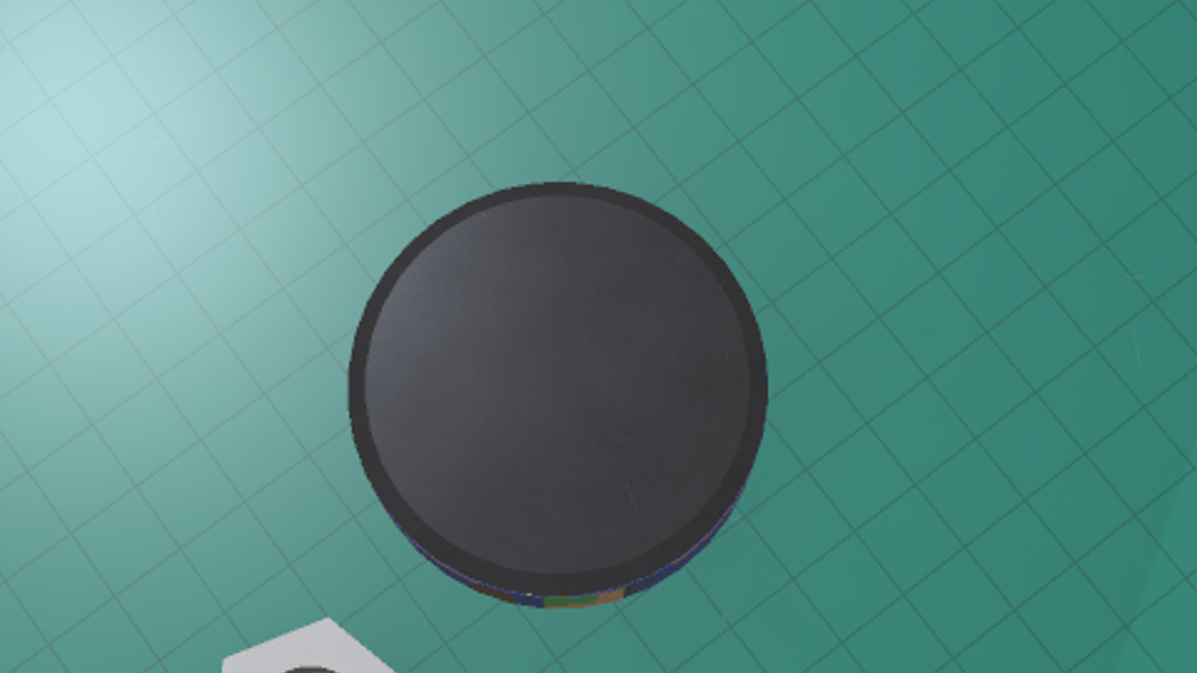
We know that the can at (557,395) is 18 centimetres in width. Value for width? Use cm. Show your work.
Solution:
Physical span ~ 18.0 cm, as given
Answer: 18.0 cm
